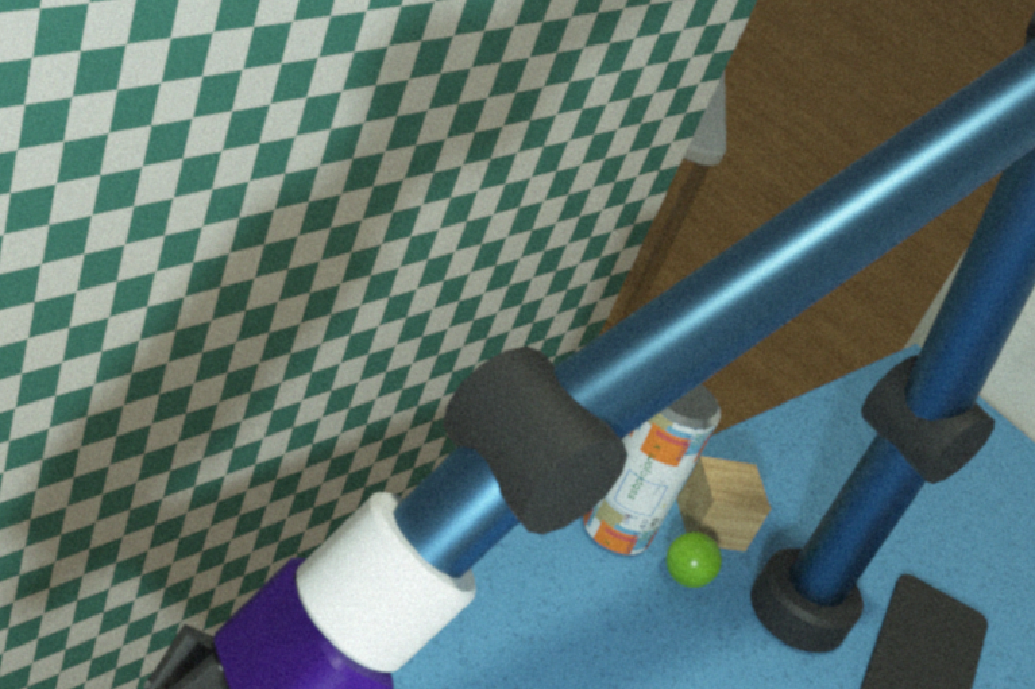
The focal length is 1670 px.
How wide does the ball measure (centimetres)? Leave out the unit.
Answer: 3.9
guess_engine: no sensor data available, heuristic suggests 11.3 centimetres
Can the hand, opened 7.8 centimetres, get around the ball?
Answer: Yes.
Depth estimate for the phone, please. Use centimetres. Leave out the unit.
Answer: 121
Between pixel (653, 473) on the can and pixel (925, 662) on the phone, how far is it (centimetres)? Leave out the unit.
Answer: 25.4
